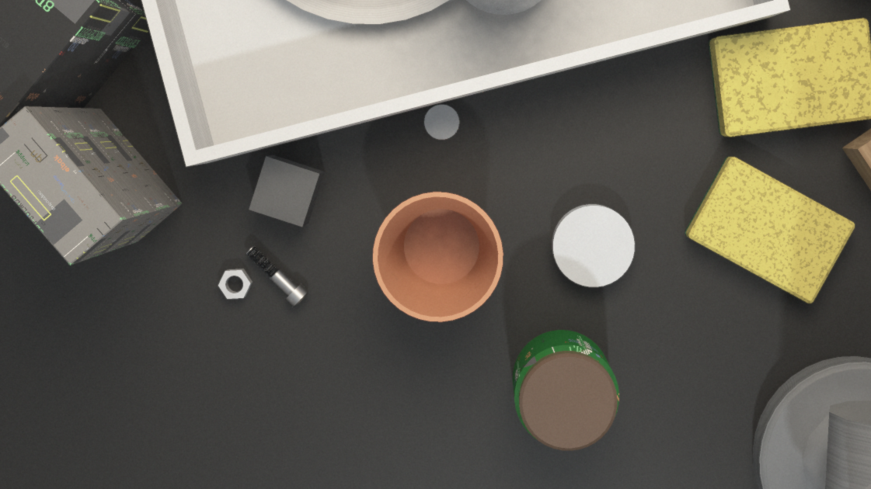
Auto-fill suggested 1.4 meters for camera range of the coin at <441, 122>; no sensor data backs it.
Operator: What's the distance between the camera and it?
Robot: 1.093 meters
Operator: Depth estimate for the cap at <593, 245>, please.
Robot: 1.079 meters
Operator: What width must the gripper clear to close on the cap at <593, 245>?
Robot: 0.056 meters
